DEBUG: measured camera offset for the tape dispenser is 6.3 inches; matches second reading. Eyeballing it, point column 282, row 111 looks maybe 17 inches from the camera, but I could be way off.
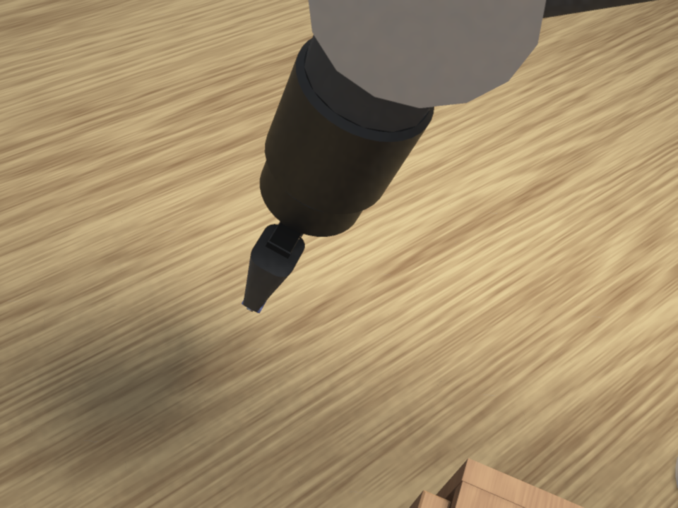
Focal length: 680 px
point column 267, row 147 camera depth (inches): 13.7
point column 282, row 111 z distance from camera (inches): 12.8
